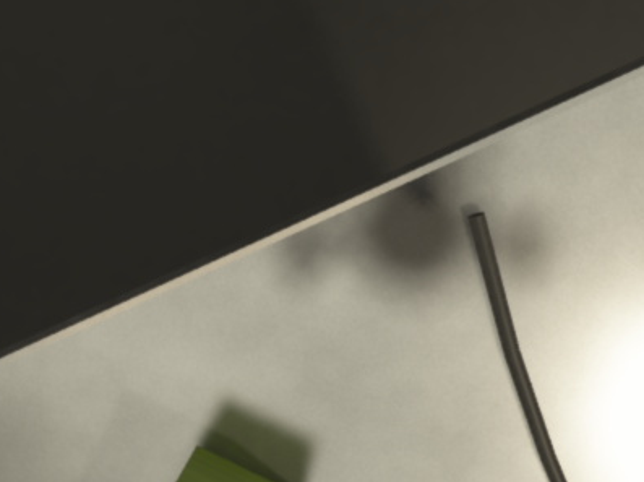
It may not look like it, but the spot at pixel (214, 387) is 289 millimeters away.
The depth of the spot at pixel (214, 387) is 289 millimeters.
